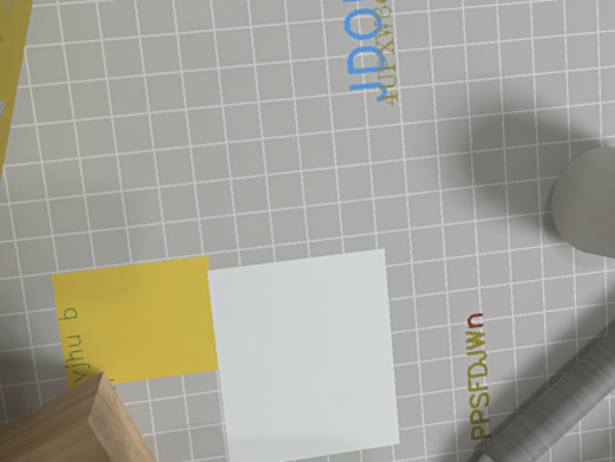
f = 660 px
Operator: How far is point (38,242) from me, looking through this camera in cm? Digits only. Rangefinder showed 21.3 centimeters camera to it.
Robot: 21.3
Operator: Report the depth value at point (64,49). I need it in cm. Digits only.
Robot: 20.9
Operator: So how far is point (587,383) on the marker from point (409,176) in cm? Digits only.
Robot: 9.8
